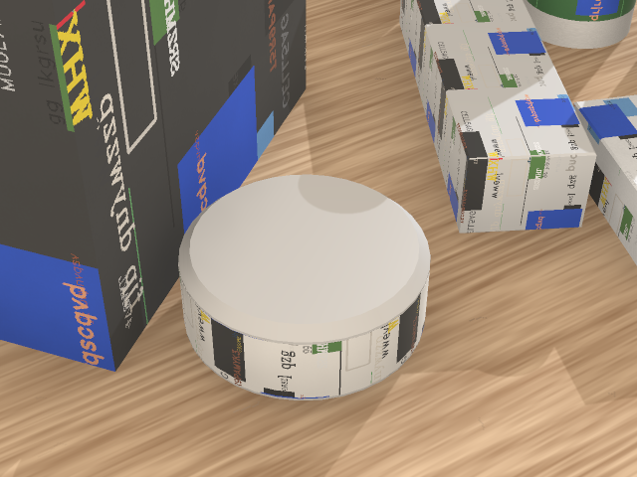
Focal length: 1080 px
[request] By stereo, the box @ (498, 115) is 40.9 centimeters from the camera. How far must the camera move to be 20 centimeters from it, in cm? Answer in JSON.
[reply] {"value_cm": 20.9}
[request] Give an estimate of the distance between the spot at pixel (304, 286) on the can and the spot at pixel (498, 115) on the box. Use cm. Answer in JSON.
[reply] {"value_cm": 11.9}
